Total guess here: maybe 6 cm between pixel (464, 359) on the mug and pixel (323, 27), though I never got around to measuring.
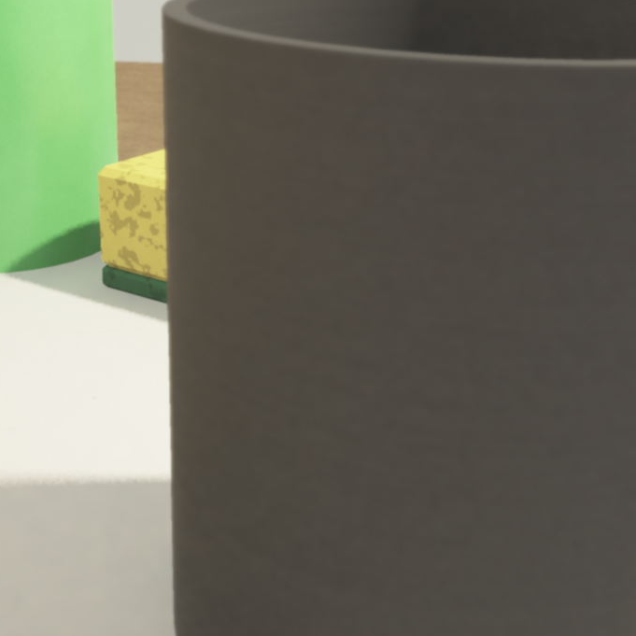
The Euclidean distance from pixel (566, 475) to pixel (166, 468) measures 11.3 cm.
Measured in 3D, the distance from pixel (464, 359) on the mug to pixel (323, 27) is 8.1 cm.
